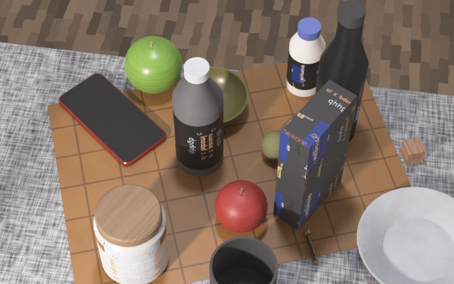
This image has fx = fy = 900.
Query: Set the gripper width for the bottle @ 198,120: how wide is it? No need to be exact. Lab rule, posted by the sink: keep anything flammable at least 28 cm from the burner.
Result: approximately 6 cm
